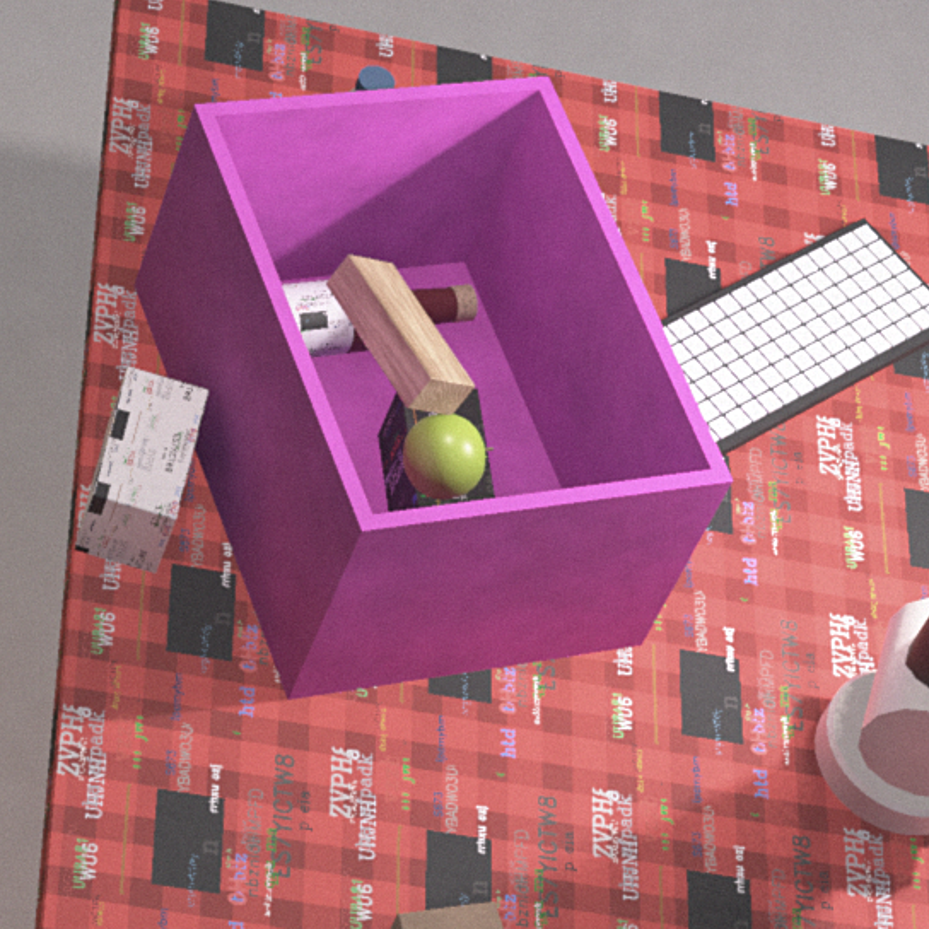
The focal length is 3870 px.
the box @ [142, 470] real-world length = 0.14 m.
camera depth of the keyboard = 3.27 m.
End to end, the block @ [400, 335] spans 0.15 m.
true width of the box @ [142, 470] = 0.07 m.
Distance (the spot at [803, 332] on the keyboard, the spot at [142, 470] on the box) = 0.66 m.
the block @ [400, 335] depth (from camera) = 2.97 m.
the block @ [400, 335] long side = 0.15 m.
